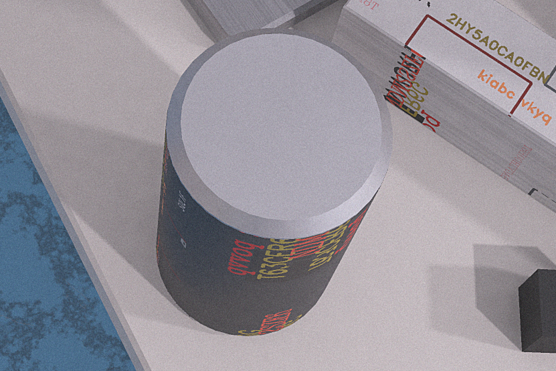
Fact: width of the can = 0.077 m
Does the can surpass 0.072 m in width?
Yes
